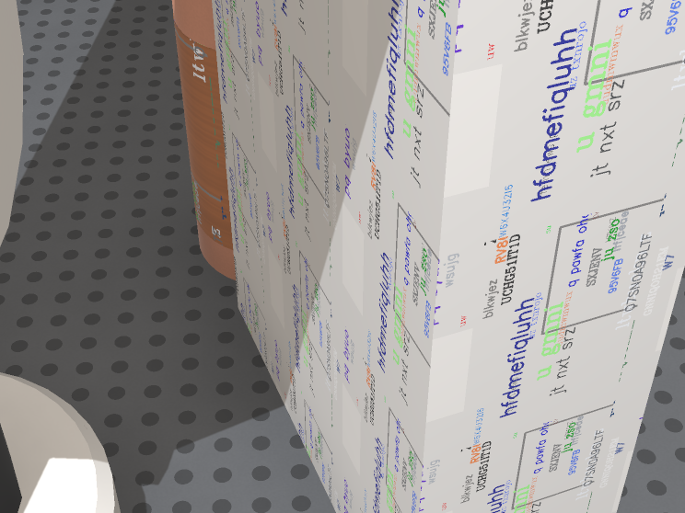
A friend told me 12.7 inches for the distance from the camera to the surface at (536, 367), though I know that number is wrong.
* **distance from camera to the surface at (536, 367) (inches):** 9.2
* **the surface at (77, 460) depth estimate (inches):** 11.9
